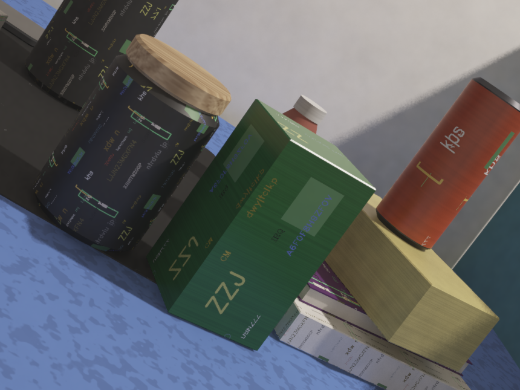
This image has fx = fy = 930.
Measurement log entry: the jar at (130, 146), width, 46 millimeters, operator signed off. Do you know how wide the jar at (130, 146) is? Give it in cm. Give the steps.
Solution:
Actual span ≈ 4.6 cm (your figure)
So the width is 4.6 cm.
